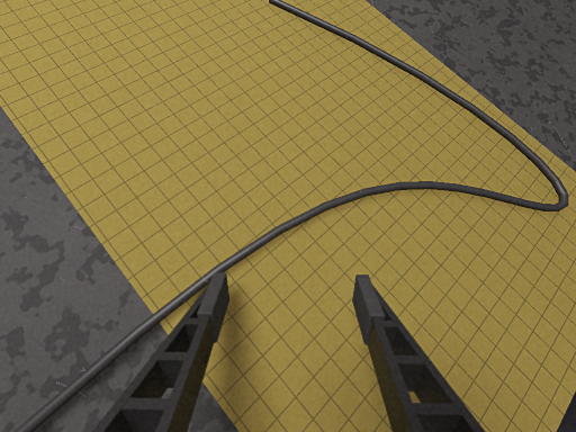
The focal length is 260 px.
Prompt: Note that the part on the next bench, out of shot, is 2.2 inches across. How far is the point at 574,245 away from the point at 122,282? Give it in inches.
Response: 10.6 inches

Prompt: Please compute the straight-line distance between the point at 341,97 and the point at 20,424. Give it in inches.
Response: 9.4 inches

